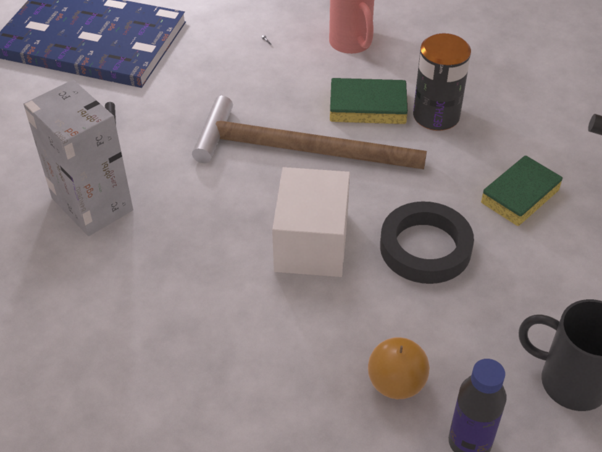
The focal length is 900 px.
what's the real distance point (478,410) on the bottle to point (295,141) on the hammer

about 490 millimetres

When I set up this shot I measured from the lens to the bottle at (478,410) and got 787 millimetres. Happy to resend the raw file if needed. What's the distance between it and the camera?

787 millimetres

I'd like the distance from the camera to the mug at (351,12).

about 1214 millimetres

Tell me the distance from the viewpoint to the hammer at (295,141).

about 1116 millimetres

